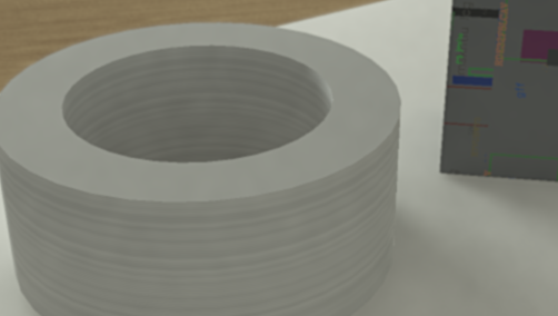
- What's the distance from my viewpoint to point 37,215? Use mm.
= 275
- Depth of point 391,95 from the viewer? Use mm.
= 305
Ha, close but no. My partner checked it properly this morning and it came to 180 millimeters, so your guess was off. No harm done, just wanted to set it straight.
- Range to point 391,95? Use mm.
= 180
